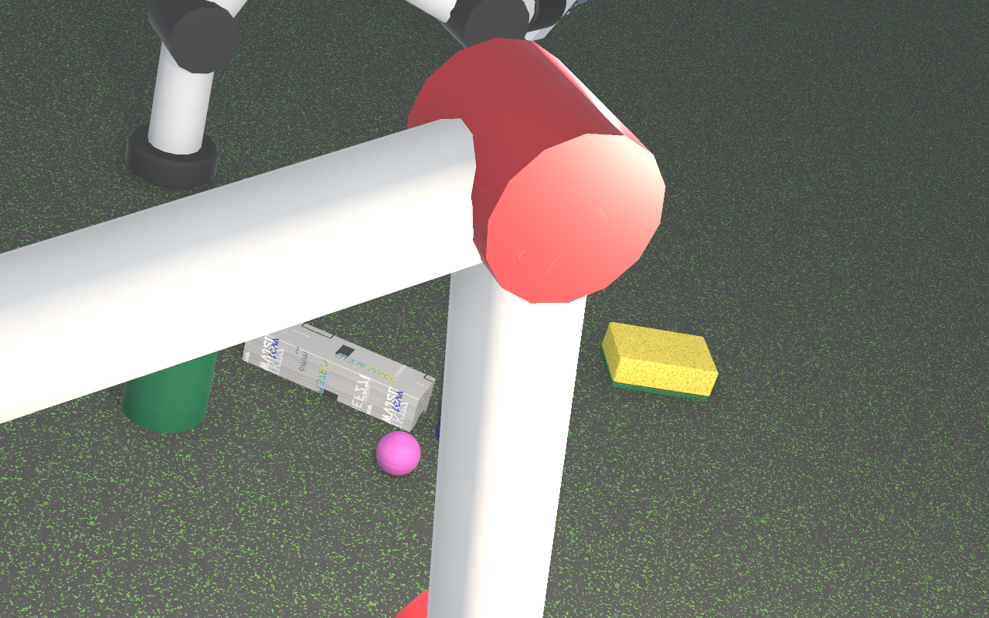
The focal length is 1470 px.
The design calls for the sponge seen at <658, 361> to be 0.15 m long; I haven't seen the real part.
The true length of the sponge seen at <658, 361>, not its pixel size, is 0.12 m.
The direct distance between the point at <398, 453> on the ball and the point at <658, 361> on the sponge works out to 0.36 m.
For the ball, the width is 0.04 m.
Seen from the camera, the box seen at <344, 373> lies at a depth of 1.37 m.
